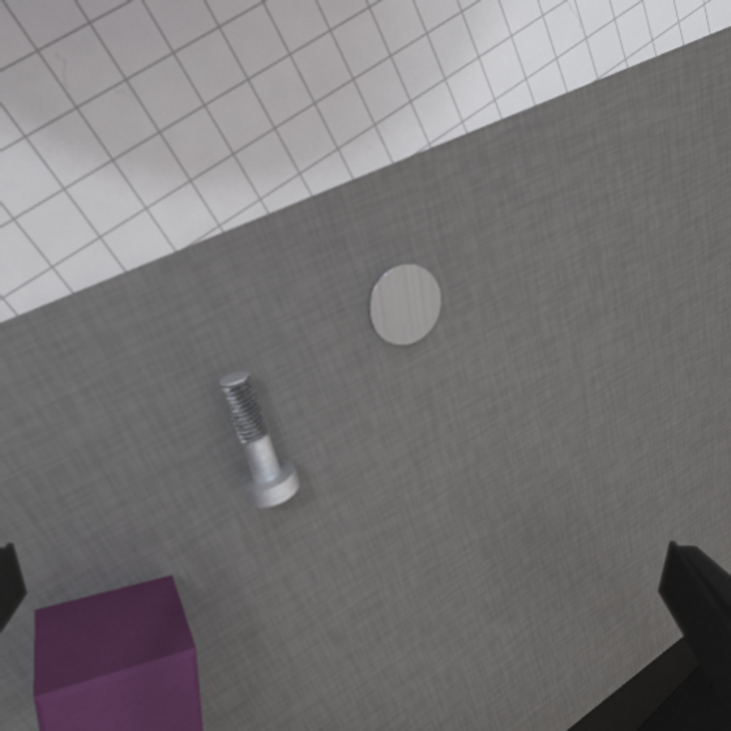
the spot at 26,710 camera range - 16.9 cm
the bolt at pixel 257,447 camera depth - 16.6 cm
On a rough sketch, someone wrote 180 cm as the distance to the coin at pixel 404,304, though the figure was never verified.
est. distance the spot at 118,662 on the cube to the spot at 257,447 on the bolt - 5.8 cm
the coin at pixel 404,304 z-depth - 18.5 cm
